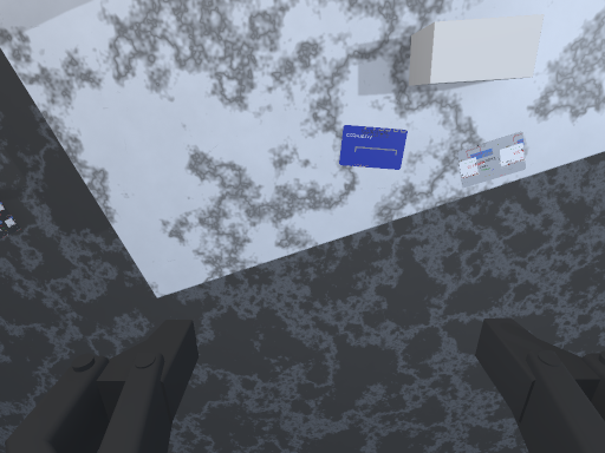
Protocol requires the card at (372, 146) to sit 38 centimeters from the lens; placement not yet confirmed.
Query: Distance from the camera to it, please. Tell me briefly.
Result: 44.7 centimeters.
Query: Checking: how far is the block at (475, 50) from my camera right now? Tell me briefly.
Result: That's 33.3 centimeters.
